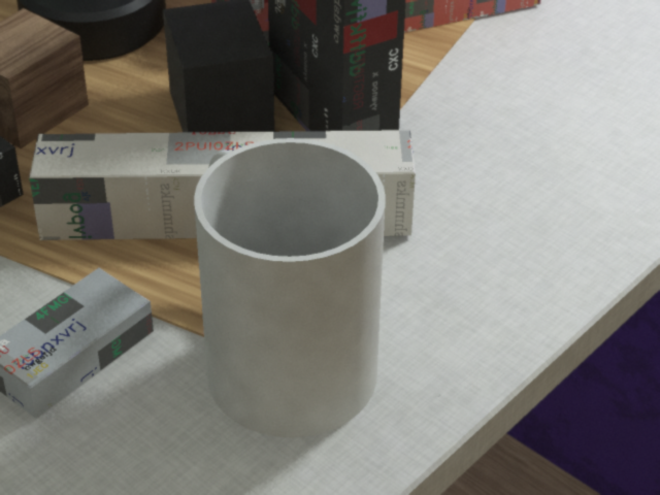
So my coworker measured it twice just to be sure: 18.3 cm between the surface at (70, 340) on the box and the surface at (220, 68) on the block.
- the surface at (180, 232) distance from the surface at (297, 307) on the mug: 16.3 cm
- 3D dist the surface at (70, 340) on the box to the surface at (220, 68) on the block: 18.3 cm
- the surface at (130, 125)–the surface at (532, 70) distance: 24.3 cm
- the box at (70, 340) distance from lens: 64.6 cm
